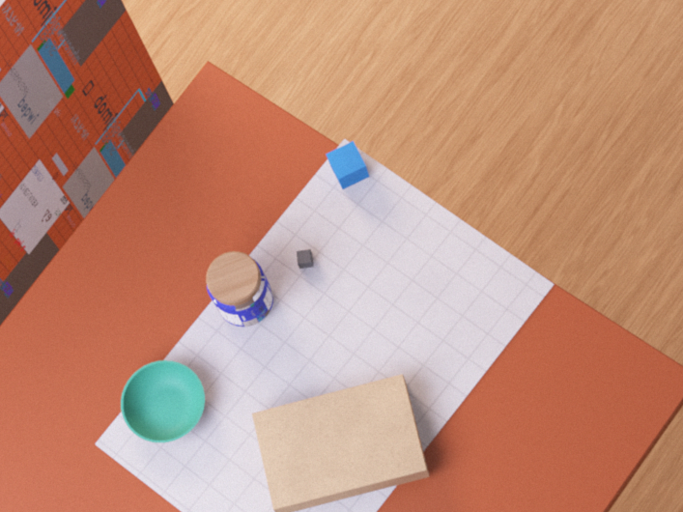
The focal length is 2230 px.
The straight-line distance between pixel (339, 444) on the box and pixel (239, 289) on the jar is 0.2 m.
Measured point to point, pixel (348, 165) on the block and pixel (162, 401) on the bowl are 0.4 m apart.
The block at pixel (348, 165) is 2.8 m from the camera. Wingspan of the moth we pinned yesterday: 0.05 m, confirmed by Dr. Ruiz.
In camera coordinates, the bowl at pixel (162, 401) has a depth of 2.8 m.
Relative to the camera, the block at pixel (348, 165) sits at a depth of 2.8 m.
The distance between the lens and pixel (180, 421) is 2.8 m.
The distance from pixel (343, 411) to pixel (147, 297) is 0.3 m.
